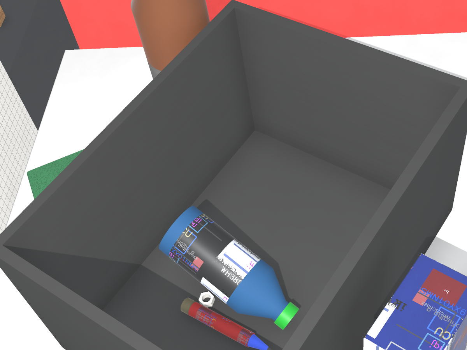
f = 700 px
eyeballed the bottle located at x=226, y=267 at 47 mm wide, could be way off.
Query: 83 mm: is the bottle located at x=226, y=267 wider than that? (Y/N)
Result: N.
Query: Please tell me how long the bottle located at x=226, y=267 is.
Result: 169 mm.
